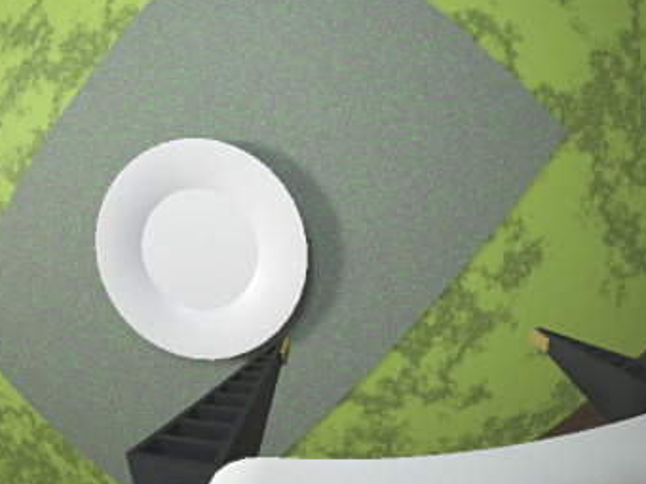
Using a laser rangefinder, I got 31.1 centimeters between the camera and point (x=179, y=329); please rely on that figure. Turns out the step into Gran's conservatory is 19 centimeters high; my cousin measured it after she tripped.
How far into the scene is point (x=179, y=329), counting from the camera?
31.1 centimeters.
